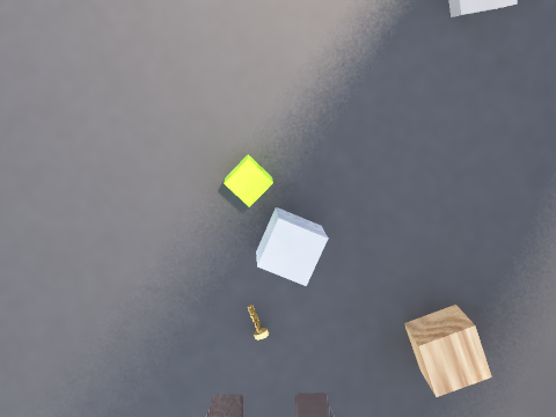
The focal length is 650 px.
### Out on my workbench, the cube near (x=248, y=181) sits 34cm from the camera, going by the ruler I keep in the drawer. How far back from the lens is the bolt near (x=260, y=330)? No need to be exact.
37cm

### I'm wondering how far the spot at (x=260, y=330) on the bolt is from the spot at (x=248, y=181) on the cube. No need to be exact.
9cm

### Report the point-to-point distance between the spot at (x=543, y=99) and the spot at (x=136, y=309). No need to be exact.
25cm

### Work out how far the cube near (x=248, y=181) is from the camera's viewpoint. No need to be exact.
34cm

